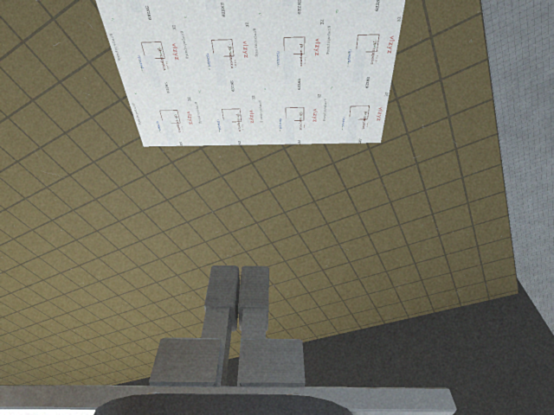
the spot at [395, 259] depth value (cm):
54.4
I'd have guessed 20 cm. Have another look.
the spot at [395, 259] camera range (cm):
54.4
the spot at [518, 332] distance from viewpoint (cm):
54.4
